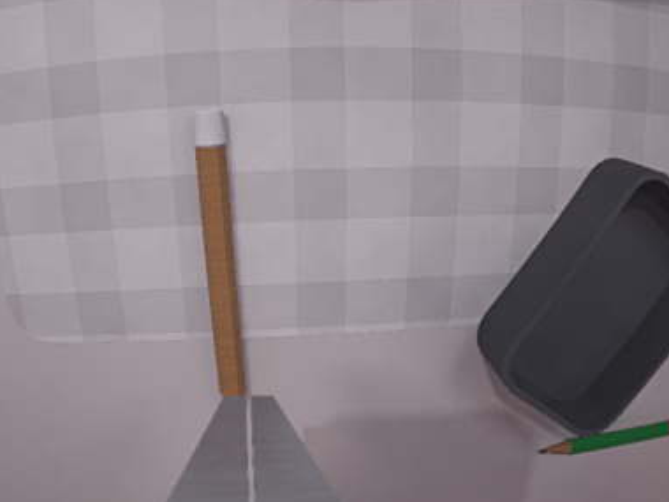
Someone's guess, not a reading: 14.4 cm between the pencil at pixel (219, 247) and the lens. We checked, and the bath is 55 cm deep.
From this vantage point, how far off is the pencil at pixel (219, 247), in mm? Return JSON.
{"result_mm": 176}
